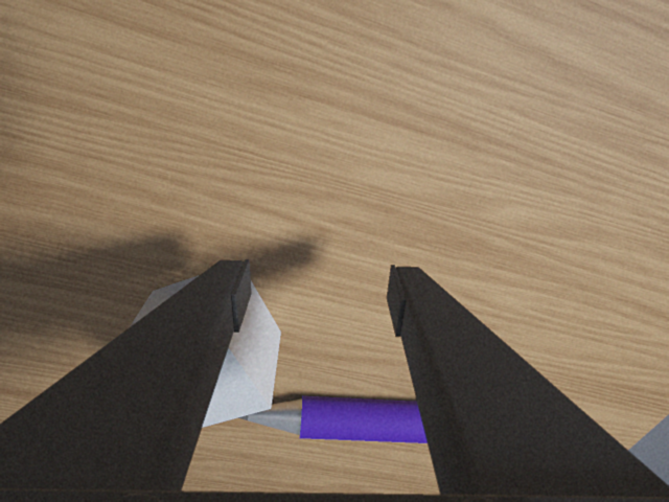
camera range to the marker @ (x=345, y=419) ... 16 cm
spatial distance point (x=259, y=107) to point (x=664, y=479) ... 222.9 cm
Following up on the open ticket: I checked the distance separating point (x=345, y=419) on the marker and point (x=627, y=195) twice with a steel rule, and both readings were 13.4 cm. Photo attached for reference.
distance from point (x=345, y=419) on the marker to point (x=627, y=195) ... 13.4 cm
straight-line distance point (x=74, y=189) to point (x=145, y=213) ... 2.2 cm
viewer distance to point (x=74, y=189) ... 12.1 cm
